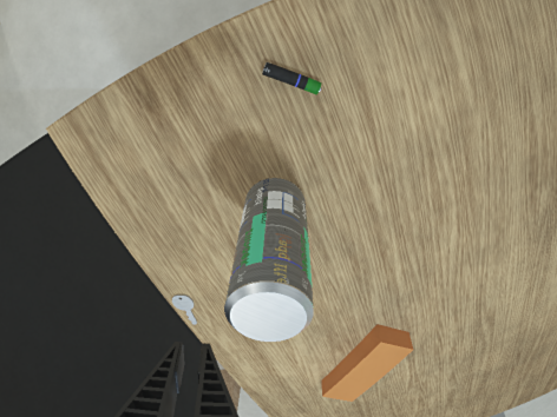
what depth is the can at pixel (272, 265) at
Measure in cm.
19.5 cm
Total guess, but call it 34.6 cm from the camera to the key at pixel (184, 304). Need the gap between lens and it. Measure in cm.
37.9 cm
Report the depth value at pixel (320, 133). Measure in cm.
27.4 cm
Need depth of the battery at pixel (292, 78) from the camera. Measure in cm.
24.1 cm
